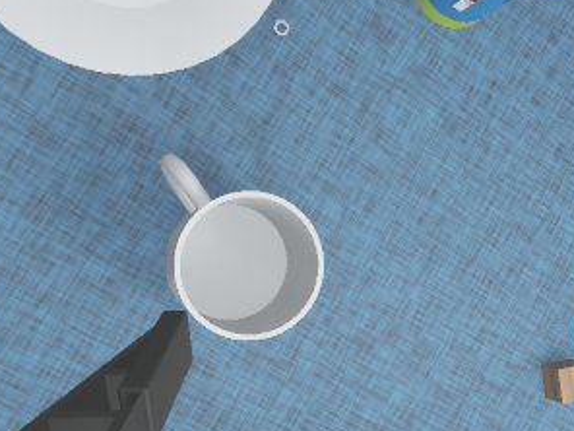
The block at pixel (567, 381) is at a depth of 558 mm.
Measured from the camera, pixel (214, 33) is 529 mm away.
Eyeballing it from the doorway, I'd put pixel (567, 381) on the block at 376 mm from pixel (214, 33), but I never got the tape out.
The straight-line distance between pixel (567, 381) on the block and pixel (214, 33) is 351 mm.
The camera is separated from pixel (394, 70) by 567 mm.
